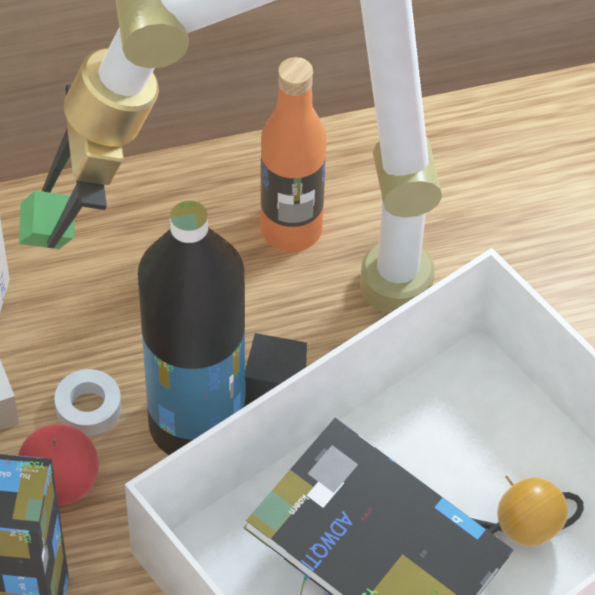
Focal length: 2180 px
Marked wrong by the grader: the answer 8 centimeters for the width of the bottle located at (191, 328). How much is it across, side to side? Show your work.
Distance ≈ 181.5 cm
Opposite edges: (141, 330), (244, 323)
Span in pixels = √((244 − 141)² + (330 − 323)²) = 103 px
True span = distance × span in pixels ÷ focal length = 181.5 × 103 ÷ 2180 = 8.6 cm
